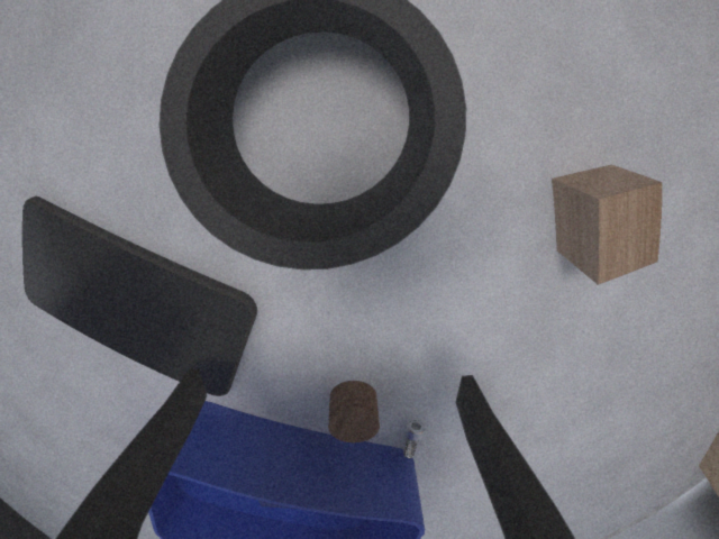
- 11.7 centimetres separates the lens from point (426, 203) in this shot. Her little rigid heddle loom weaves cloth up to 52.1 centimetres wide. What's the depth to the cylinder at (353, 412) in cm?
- about 19.3 centimeters
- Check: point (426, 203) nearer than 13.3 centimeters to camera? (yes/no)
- yes
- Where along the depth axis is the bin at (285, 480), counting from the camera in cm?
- about 19.3 centimeters
